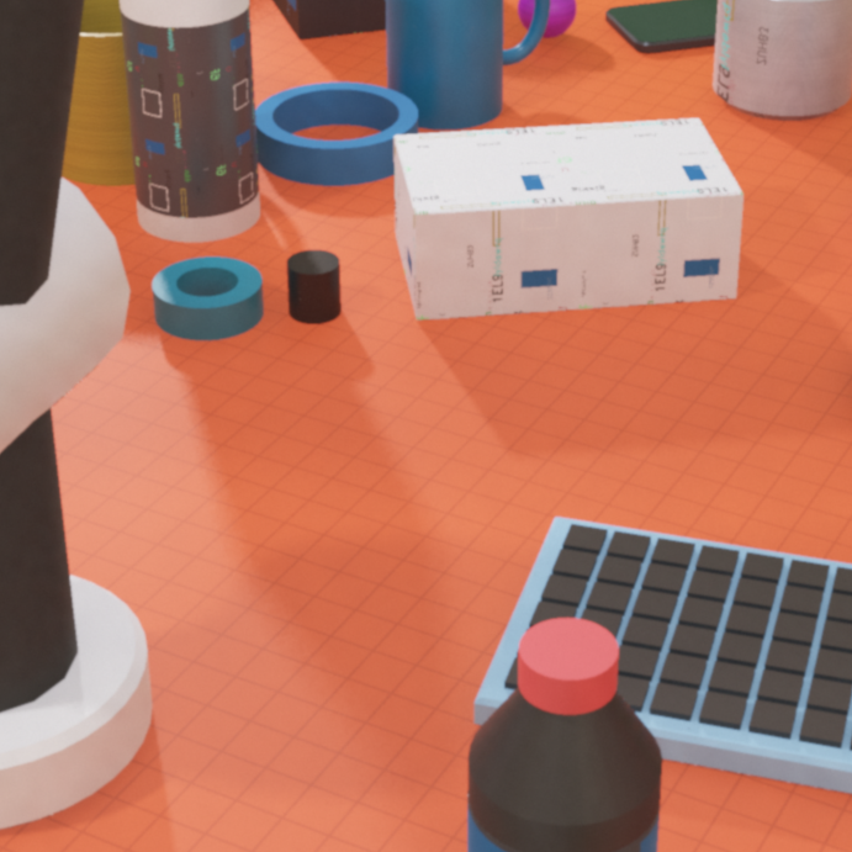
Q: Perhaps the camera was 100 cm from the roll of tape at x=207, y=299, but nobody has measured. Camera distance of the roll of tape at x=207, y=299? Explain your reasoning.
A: Physical size ≈ 5.5 cm
Edges: (153, 302), (261, 295)
Size in pixels = √((261 - 153)² + (302 - 295)²) = 108 px
Focal length ≈ 2120 px
Distance from the camera = focal length × physical size / size in pixels = 2120 × 5.5 / 108 = 108.0 cm
